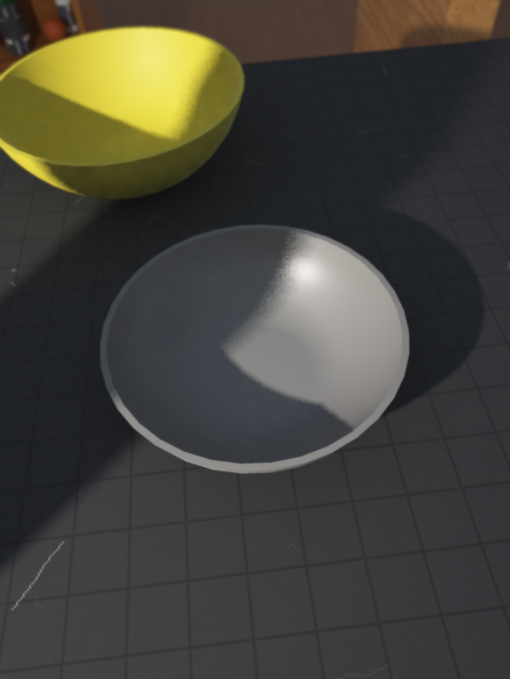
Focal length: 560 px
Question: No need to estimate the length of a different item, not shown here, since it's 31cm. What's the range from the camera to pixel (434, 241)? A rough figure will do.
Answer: About 34cm

